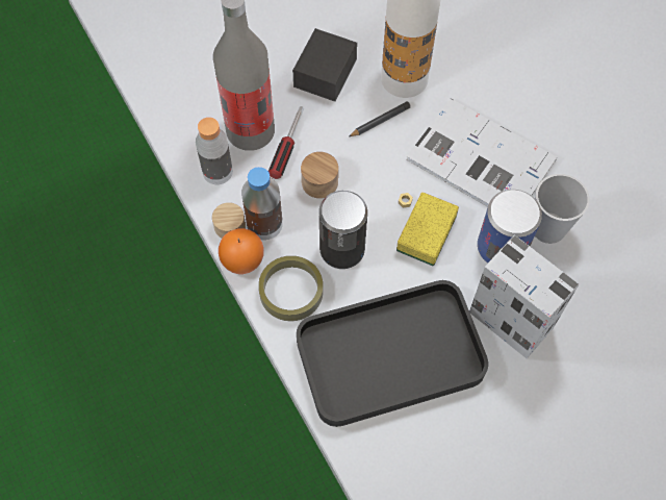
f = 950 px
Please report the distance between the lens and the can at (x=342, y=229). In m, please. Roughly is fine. about 1.3 meters
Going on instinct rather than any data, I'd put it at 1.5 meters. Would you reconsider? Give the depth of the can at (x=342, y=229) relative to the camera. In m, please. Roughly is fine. about 1.3 meters
